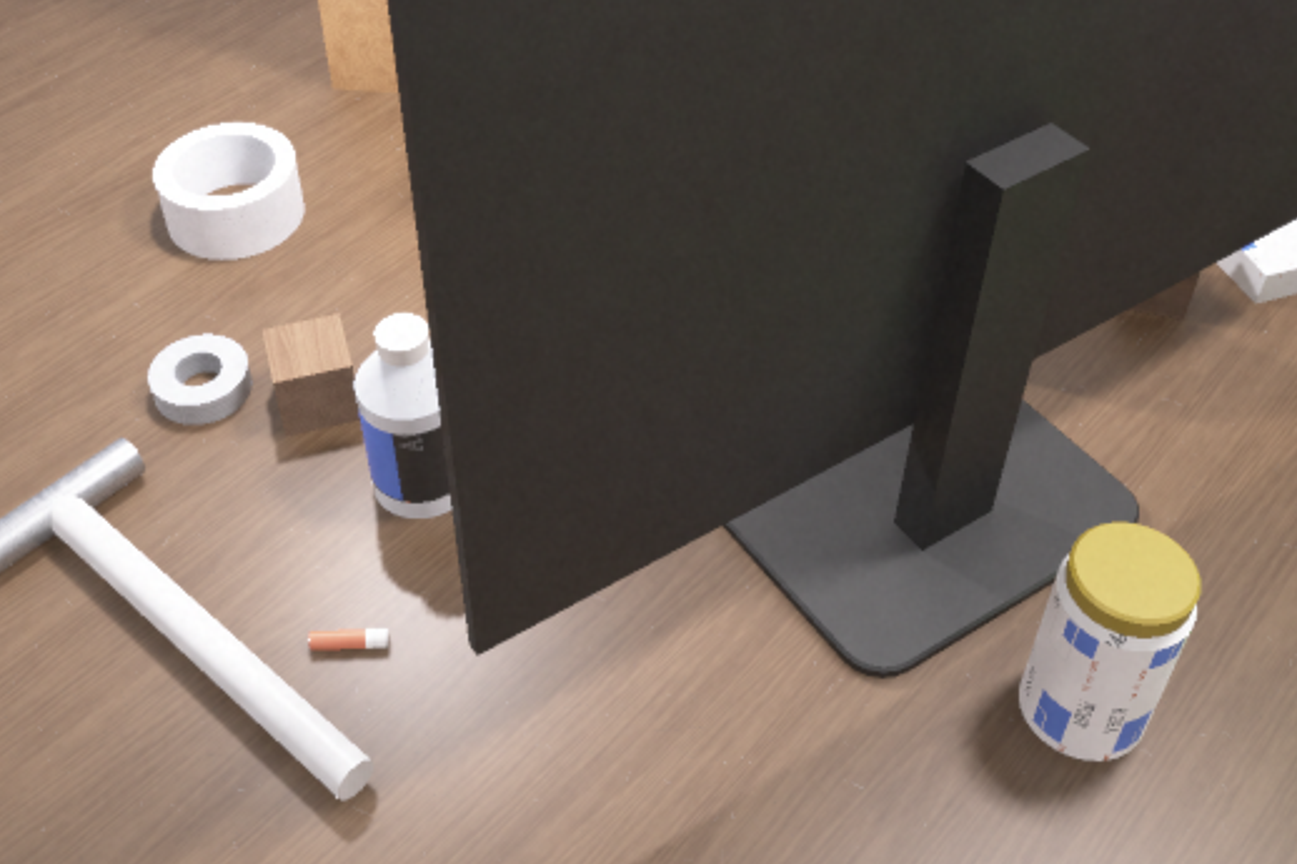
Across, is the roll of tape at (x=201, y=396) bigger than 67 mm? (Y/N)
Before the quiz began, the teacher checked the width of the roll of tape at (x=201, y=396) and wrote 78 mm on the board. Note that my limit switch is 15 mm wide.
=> Y.
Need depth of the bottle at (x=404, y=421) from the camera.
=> The distance from the camera to the bottle at (x=404, y=421) is 1061 mm.
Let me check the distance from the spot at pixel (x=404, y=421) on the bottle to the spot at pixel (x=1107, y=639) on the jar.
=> A string stretched from the spot at pixel (x=404, y=421) on the bottle to the spot at pixel (x=1107, y=639) on the jar would measure 489 mm.
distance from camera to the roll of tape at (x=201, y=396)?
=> Measured from the camera, the roll of tape at (x=201, y=396) is 1204 mm away.
